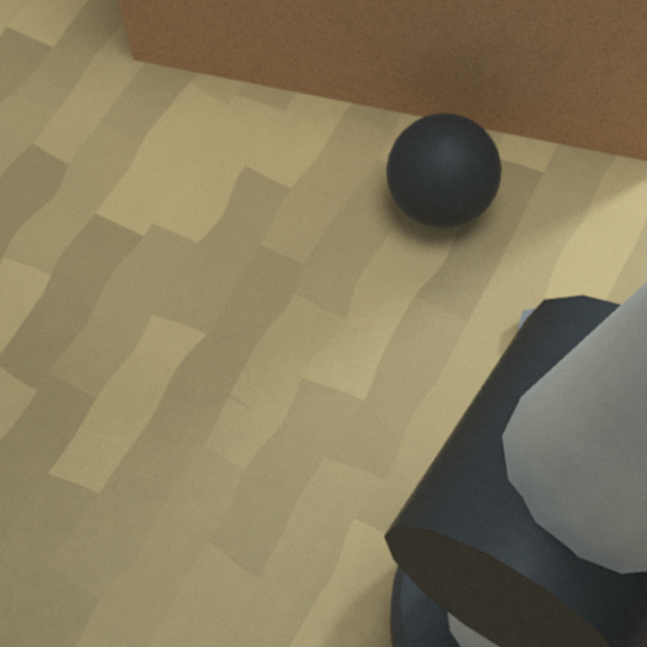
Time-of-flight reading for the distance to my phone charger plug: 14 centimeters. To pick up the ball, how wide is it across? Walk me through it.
Distance ≈ 60.8 cm
Opposite edges: (403, 130), (484, 211)
Apparent size = √((484 − 403)² + (211 − 130)²) = 115 px
Focal length ≈ 1240 px
Real size = distance × apparent size / focal length = 60.8 × 115 / 1240 = 5.6 cm
